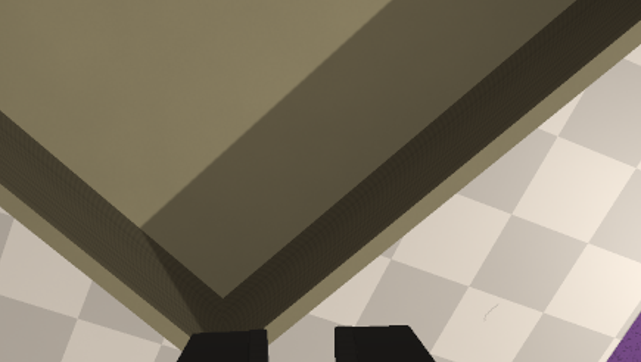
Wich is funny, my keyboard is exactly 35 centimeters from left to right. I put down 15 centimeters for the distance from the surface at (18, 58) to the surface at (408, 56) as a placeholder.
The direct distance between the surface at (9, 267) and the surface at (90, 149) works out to 5 centimeters.
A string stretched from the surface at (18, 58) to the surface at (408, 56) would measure 10.9 centimeters.
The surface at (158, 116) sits 25.8 centimeters from the camera.
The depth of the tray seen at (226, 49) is 25.1 centimeters.
